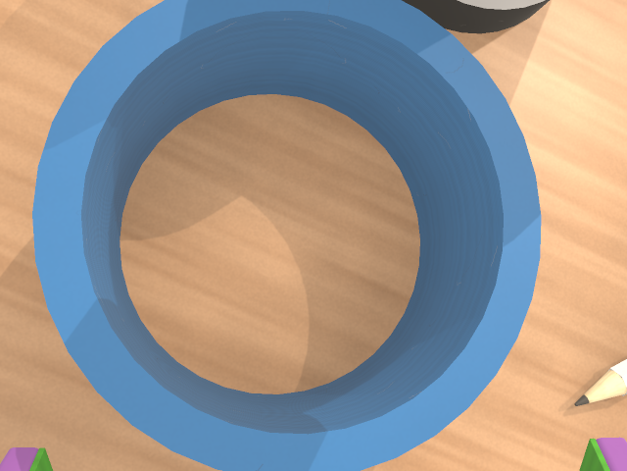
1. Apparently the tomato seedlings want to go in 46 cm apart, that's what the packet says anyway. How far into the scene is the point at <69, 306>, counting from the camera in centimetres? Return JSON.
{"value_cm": 10.5}
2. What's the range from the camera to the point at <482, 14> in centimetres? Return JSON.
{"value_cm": 16.4}
